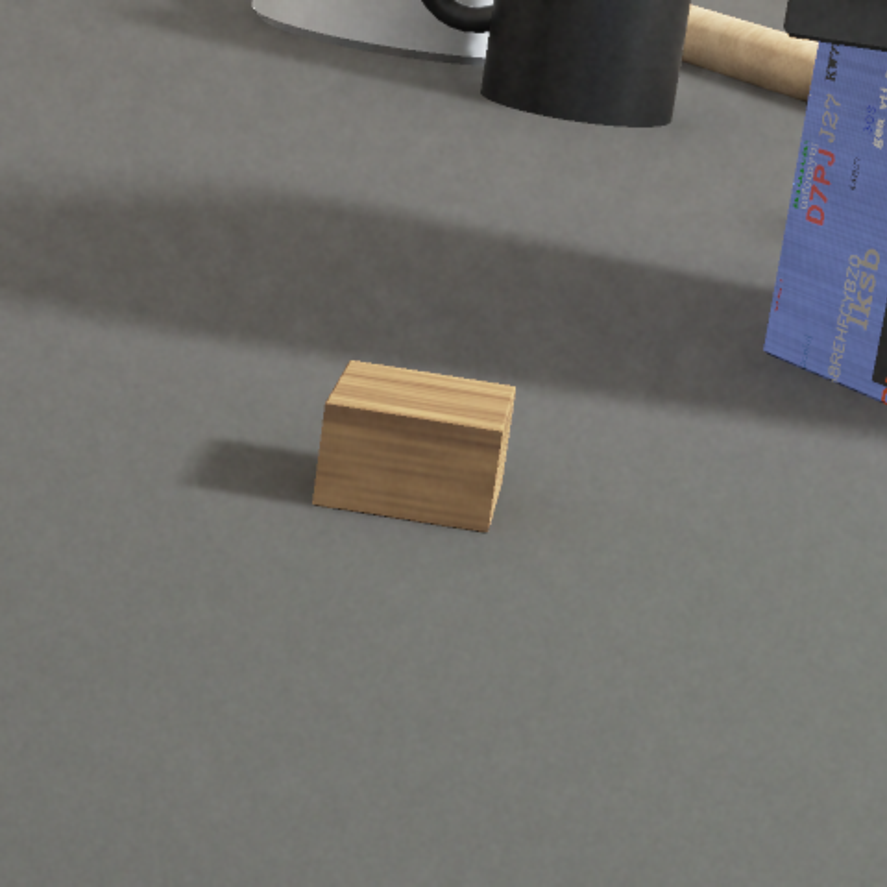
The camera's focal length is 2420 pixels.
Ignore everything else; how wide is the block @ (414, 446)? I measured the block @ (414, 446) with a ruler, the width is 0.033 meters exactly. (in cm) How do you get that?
Real size ≈ 3.3 cm (your figure)
So the width is 3.3 cm.
